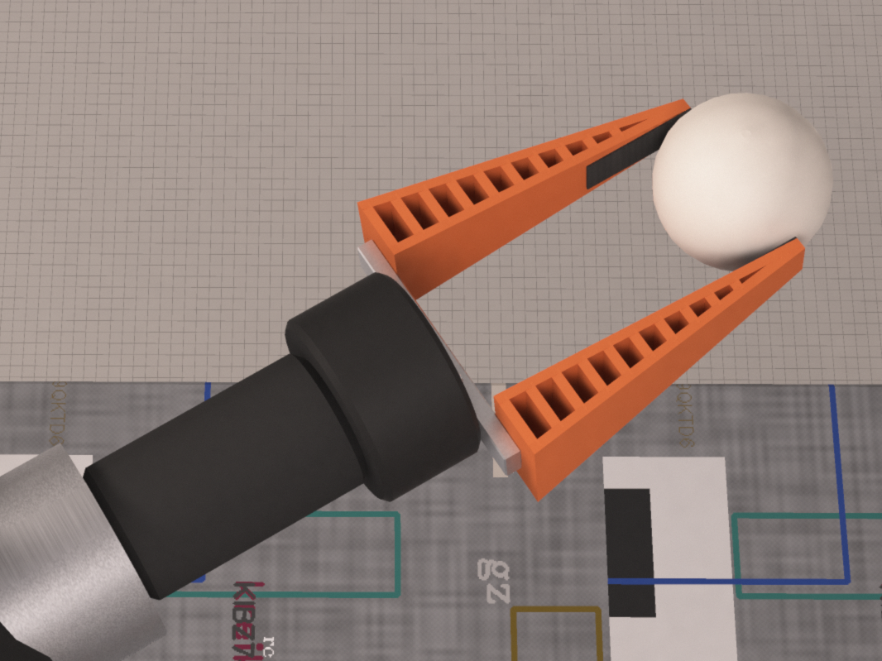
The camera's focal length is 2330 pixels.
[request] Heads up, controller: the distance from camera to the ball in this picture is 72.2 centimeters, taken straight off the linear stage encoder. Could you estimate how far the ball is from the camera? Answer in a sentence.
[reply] That's 72.2 centimeters.
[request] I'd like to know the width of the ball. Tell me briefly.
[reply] 5.6 centimeters
